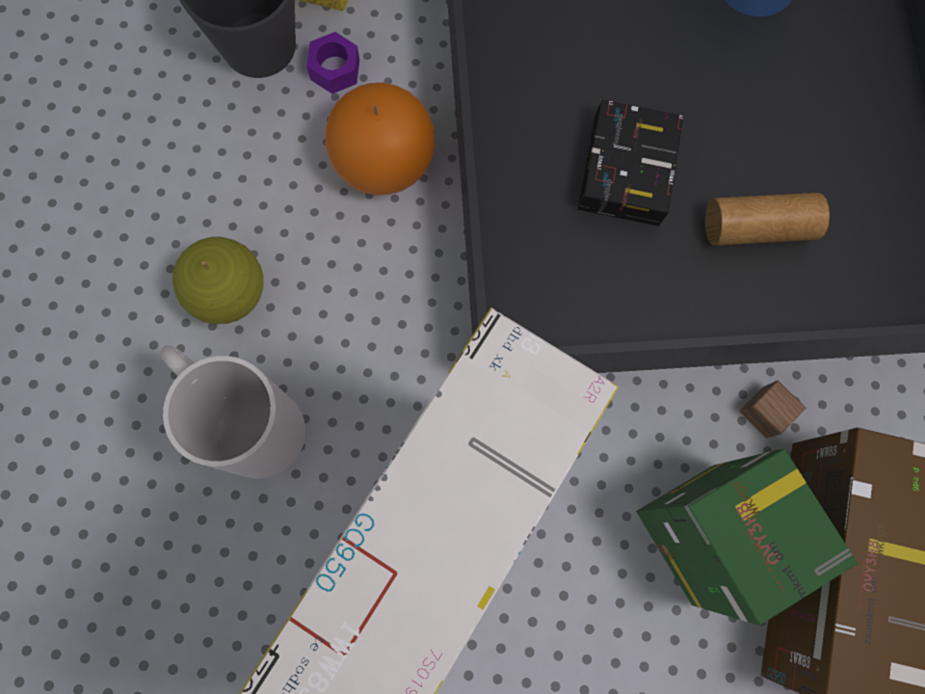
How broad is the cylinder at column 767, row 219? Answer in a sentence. The width of the cylinder at column 767, row 219 is 3.5 cm.
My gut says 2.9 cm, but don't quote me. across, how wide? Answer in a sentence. The span of the cylinder at column 767, row 219 from edge to edge is 3.5 cm.
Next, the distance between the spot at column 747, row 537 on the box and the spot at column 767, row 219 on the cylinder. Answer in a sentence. A string stretched from the spot at column 747, row 537 on the box to the spot at column 767, row 219 on the cylinder would measure 25.7 cm.
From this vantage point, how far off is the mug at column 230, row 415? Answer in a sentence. The mug at column 230, row 415 has a depth from the camera of 58.8 cm.
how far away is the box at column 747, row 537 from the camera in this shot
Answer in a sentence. The range from the camera to the box at column 747, row 537 is 46.1 cm.
